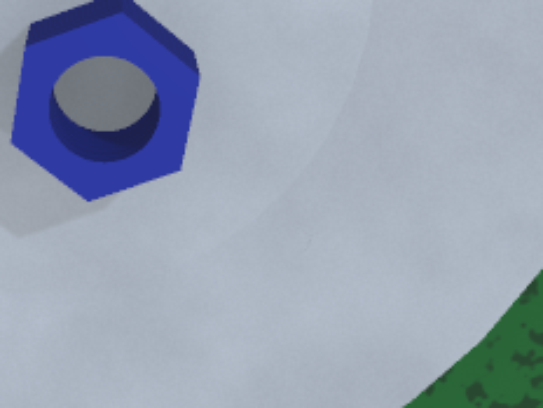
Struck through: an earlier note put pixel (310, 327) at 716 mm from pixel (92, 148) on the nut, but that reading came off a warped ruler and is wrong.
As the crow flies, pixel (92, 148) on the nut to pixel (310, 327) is 73 mm.
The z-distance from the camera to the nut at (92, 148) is 265 mm.
